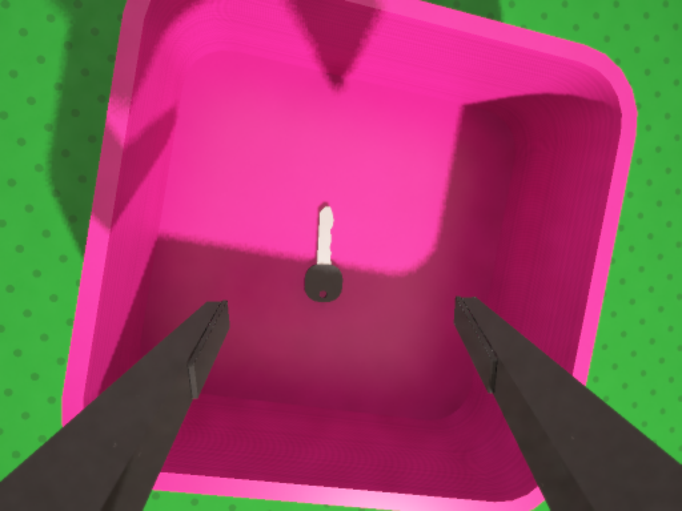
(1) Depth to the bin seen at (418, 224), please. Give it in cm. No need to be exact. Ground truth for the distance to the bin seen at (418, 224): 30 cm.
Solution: 30 cm
